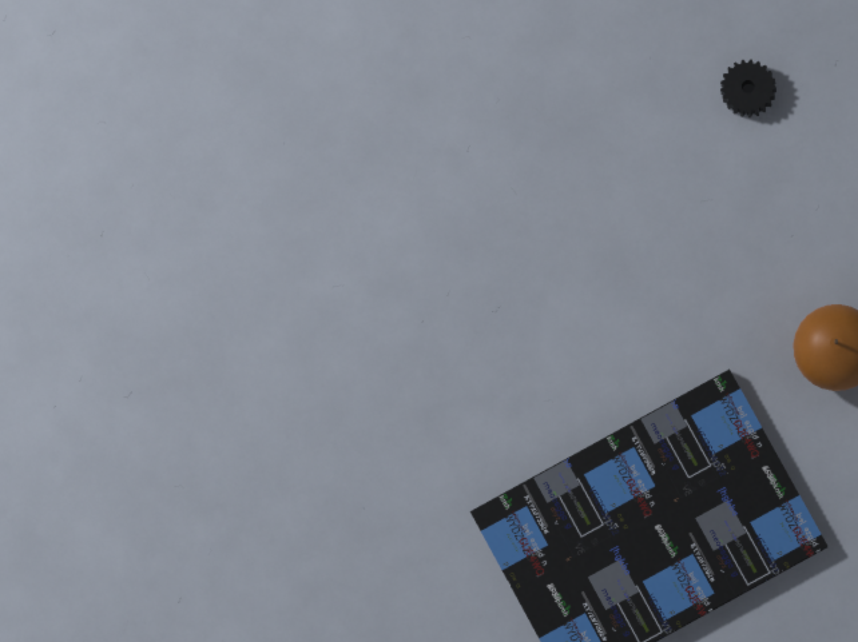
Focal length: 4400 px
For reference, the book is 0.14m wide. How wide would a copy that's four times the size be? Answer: That would be 0.56m.
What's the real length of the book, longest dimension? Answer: The longest visible dimension of the book is 0.2m.
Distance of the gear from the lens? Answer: The distance between the lens and the gear is 3.06m.
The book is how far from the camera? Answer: The z-distance from the camera to the book is 3.03m.
